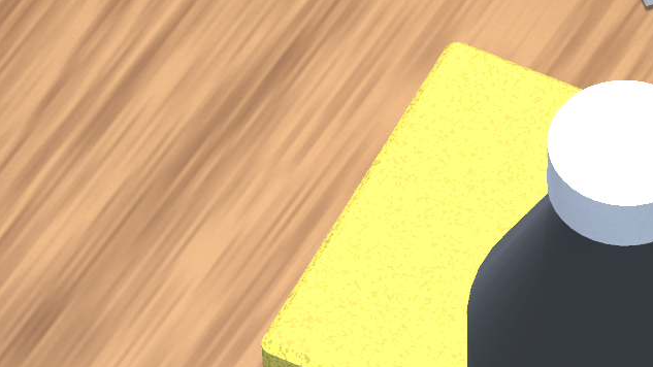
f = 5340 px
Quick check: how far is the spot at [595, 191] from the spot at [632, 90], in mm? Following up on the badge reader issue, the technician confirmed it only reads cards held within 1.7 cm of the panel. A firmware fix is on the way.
25 mm

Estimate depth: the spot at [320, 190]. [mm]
1253 mm

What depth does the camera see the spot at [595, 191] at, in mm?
1011 mm

